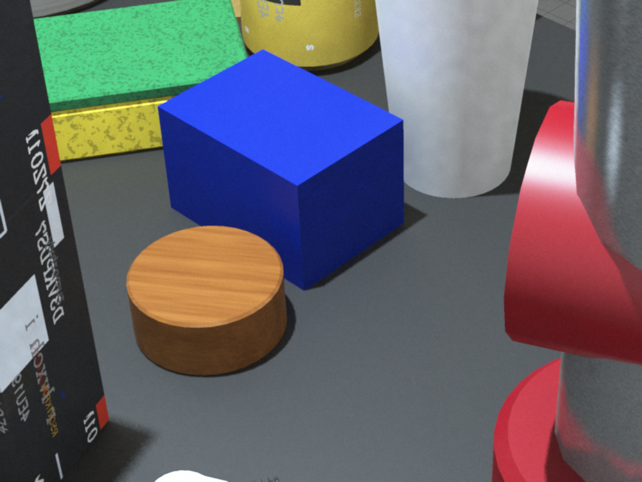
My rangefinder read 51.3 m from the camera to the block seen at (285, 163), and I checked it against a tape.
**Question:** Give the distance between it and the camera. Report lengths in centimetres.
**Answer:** That 51.3 m doesn't fit this picture. I'd estimate 51.3 cm.

